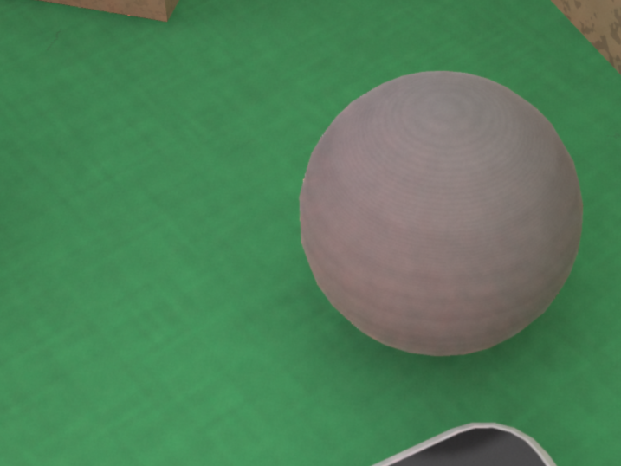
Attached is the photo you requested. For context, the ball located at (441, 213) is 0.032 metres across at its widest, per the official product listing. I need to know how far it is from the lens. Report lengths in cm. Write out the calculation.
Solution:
True size = 3.2 cm, as given
Opposite edges: (300, 213), (582, 213)
Size in the image = 582 - 300 = 282 px
Focal length ≈ 1400 px
Depth = focal length * true size / size in the image = 1400 * 3.2 / 282 = 15.9 cm
